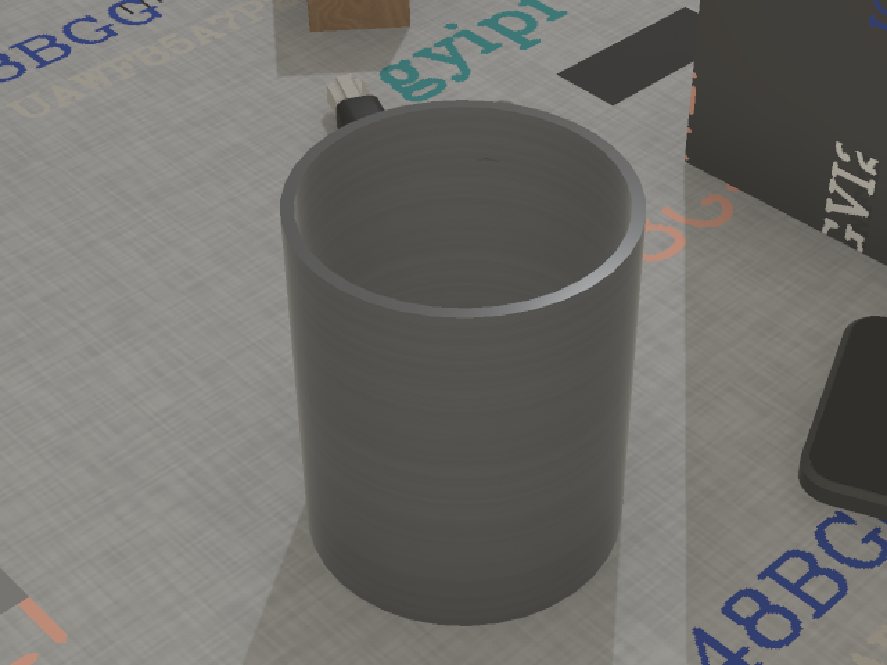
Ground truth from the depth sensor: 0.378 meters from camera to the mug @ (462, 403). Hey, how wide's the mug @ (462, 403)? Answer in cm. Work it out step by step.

Depth ≈ 37.8 cm (as stated)
Endpoints: (294, 362), (634, 362)
Apparent span = 634 - 294 = 340 px
Focal length ≈ 1730 px
Real span = depth * apparent span / focal length = 37.8 * 340 / 1730 = 7.4 cm
